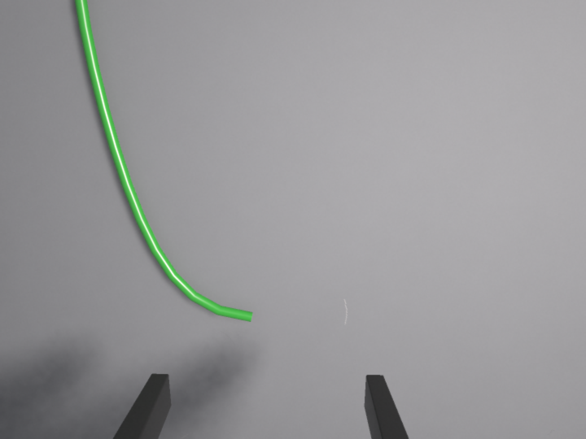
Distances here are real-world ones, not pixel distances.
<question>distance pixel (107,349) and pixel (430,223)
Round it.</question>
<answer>Straight line: 20 cm.</answer>
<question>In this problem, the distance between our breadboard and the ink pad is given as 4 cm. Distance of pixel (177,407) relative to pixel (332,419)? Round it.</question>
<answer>It's about 10 cm.</answer>
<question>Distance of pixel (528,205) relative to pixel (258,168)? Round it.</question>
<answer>roughly 15 cm</answer>
